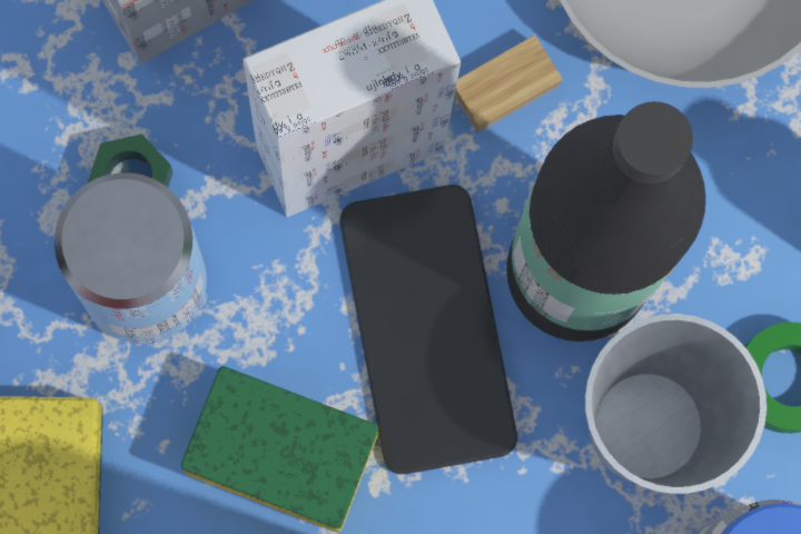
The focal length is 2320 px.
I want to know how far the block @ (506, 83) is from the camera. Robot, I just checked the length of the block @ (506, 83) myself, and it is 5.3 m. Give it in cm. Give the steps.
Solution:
5.3 m can't be right, so I'll go by the picture.
Physical span ≈ 5.3 cm
Edges: (463, 108), (548, 58)
Span in pixels = sqrt((548 - 463)^2 + (108 - 58)^2) = 99 px
Distance = focal length * physical span / span in pixels = 2320 * 5.3 / 99 = 124.2 cm
